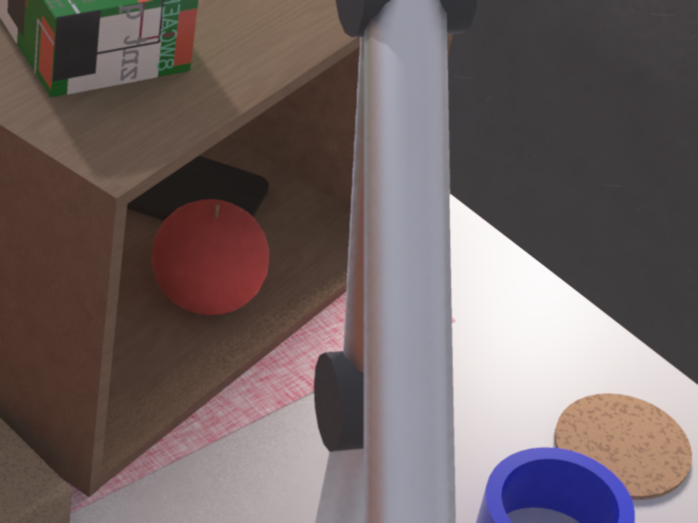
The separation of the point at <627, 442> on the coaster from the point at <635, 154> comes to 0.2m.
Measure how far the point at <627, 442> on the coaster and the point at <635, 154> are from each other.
0.2m

